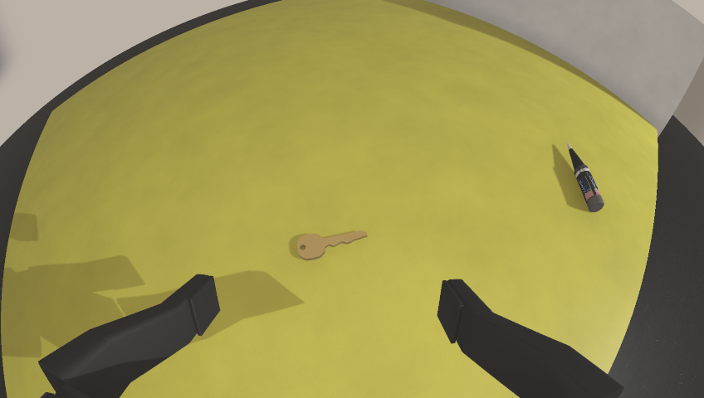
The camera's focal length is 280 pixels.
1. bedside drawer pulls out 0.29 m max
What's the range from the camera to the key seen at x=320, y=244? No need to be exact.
0.18 m
